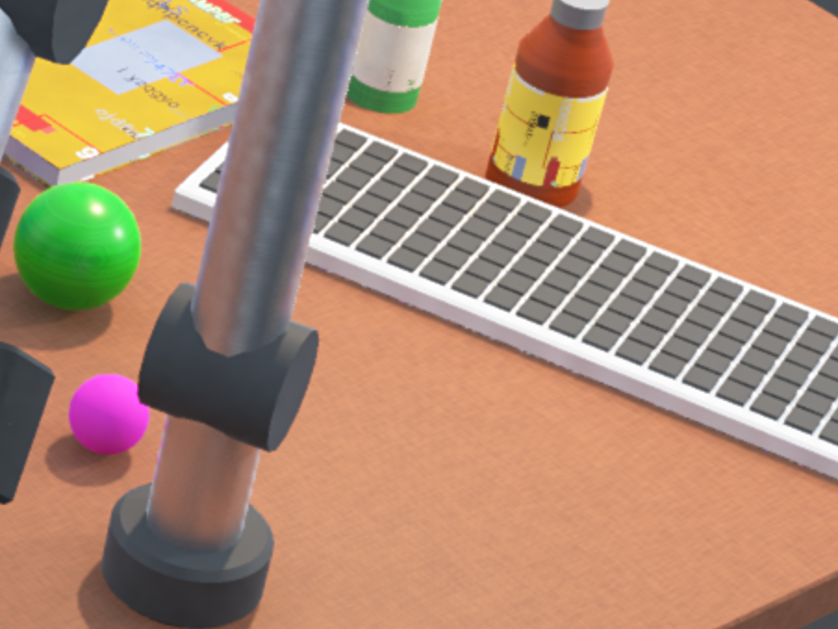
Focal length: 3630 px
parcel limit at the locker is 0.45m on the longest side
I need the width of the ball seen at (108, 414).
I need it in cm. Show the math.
Depth: about 178.3 cm
Edge pixels: (69, 414), (147, 414)
Apparent span = 147 - 69 = 78 px
Actual span = depth * apparent span / focal length = 178.3 * 78 / 3630 = 3.8 cm
